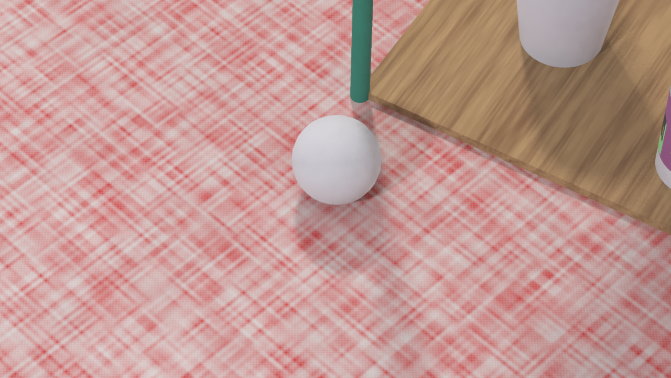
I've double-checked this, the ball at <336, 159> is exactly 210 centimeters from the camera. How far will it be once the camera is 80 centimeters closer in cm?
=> It works out to 130 centimeters.
